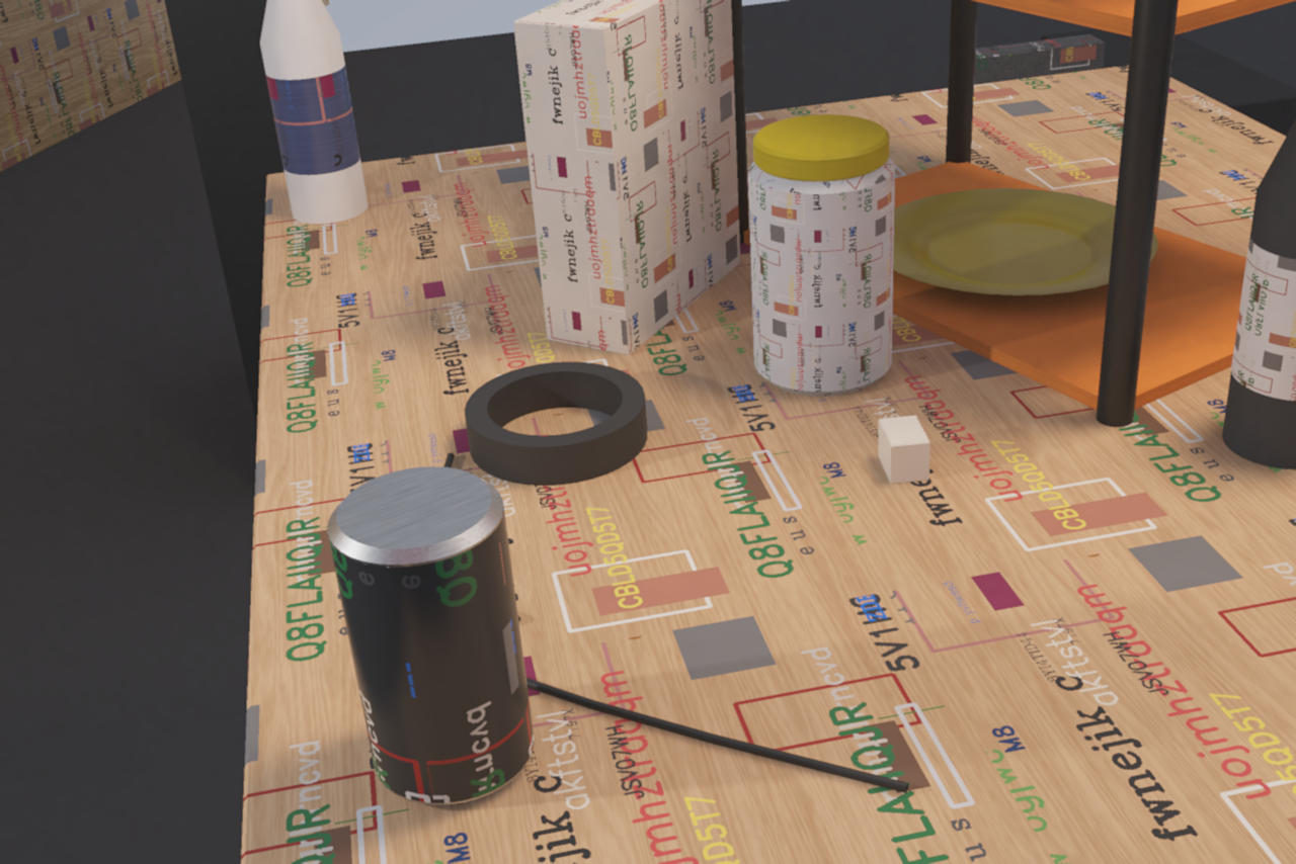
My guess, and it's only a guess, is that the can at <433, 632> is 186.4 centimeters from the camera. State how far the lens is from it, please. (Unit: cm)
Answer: 54.9 centimeters
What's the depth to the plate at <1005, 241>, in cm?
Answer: 102.7 centimeters
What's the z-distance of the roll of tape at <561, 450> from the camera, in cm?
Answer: 79.5 centimeters
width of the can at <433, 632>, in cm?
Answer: 6.4 centimeters
